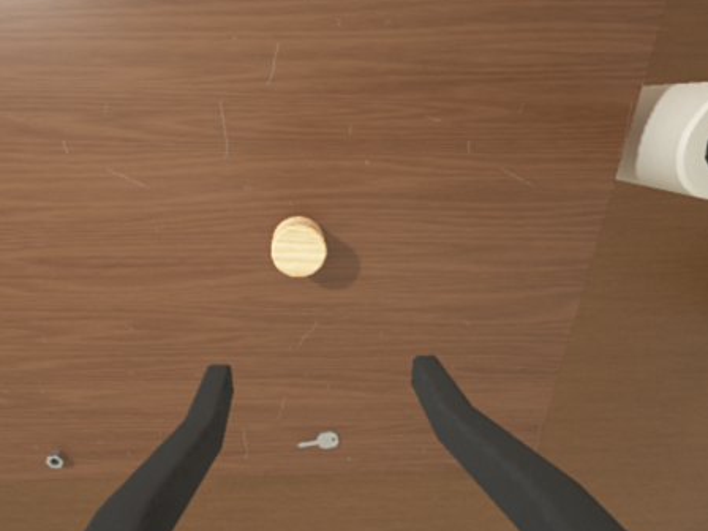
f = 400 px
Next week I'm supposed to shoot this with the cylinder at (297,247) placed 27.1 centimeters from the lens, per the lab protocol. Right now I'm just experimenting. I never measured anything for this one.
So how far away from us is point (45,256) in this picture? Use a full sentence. The distance from the camera to point (45,256) is 31.5 centimeters.
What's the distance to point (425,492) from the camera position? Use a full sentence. Relative to the camera, point (425,492) sits at a depth of 173.3 centimeters.
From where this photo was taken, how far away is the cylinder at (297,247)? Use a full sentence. The distance from the camera to the cylinder at (297,247) is 31.8 centimeters.
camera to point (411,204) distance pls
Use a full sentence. The range from the camera to point (411,204) is 35.1 centimeters.
